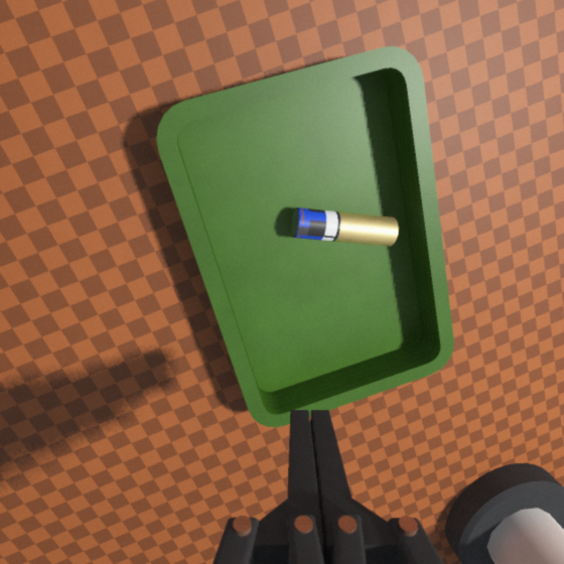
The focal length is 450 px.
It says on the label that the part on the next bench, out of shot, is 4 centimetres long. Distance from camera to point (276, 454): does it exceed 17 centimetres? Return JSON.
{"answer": true}
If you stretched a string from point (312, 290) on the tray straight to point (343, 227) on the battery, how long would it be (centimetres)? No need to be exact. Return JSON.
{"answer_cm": 4}
